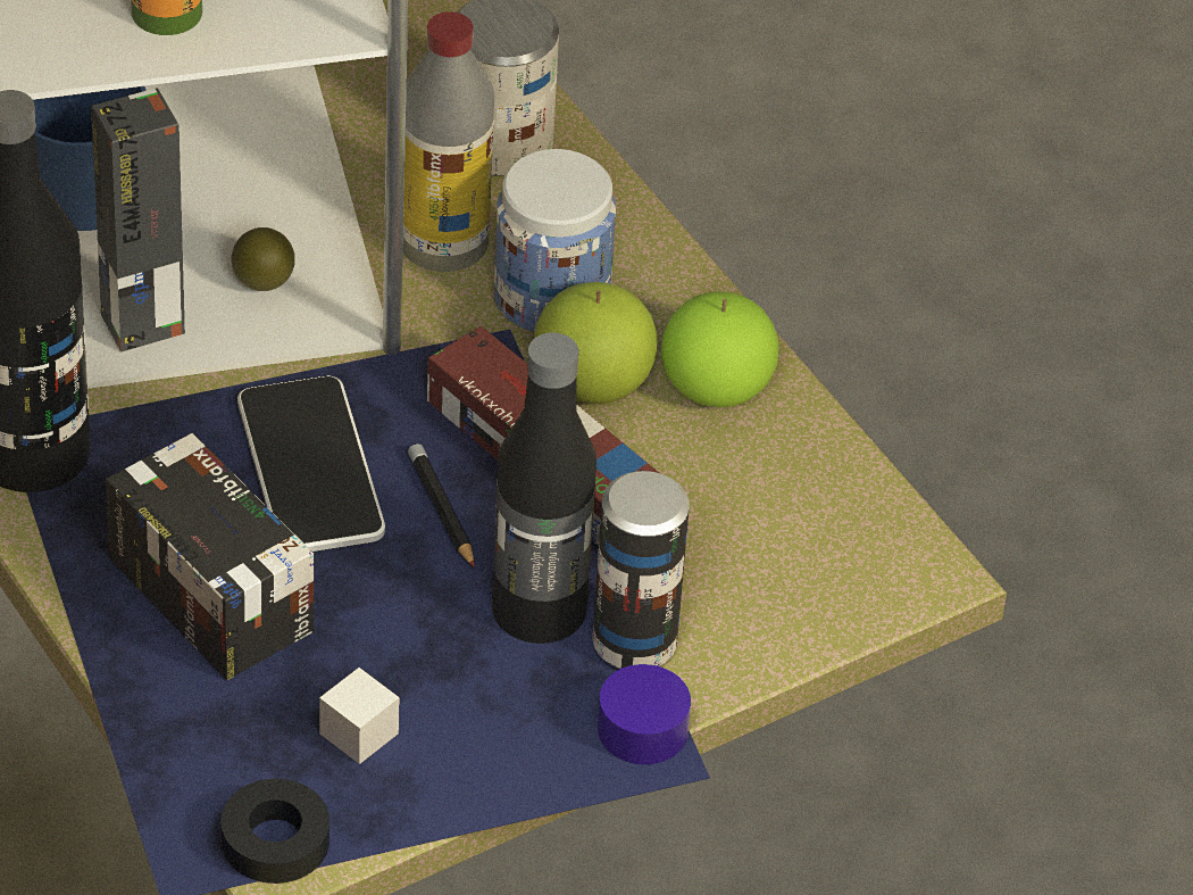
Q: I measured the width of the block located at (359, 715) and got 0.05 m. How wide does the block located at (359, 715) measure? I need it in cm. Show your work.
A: Actual size ≈ 5.0 cm (your figure)
No estimate is needed, so the answer is 5.0 cm.
